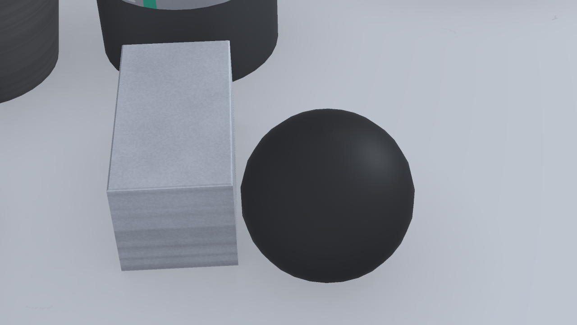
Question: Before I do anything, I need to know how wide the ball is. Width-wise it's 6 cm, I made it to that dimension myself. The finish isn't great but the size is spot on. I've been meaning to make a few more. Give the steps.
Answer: Real size = 6.0 cm (your figure)
No estimate is needed, so the answer is 6.0 cm.
